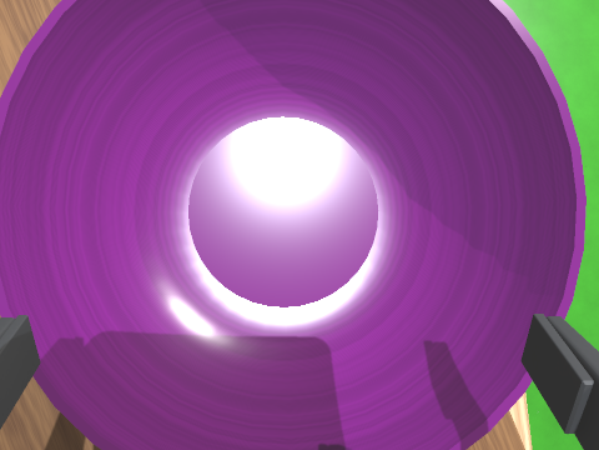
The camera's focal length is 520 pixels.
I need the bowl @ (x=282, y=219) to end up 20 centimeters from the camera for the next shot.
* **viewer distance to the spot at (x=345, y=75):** 19.5 centimeters.
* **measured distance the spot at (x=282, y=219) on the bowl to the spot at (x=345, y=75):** 5.9 centimeters.
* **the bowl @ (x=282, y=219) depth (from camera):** 19.8 centimeters.
